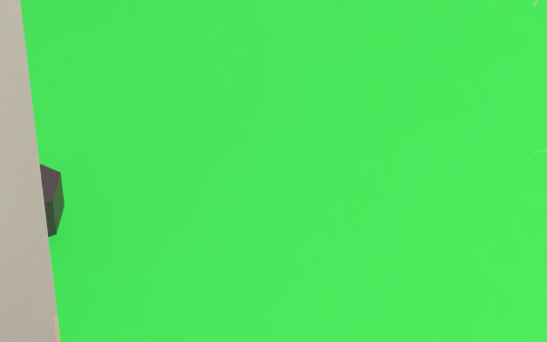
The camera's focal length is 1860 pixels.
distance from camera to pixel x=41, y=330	15.7 inches
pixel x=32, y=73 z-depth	19.3 inches
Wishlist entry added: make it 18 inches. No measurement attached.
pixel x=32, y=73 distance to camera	19.3 inches
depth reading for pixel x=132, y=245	17 inches
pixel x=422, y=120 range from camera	18.5 inches
